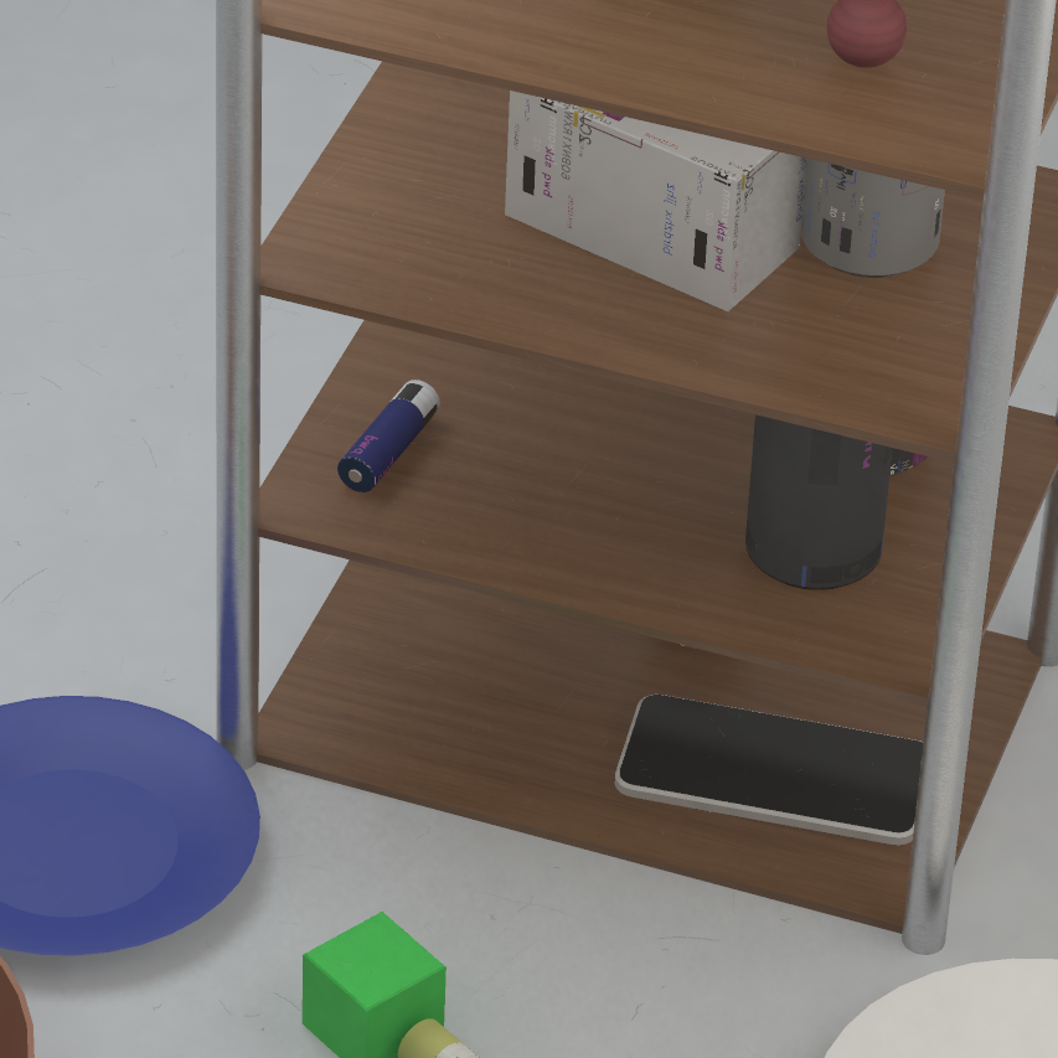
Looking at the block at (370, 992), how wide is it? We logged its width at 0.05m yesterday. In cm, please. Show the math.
Physical size ~ 5.0 cm (as stated)
No estimate is needed, so the answer is 5.0 cm.
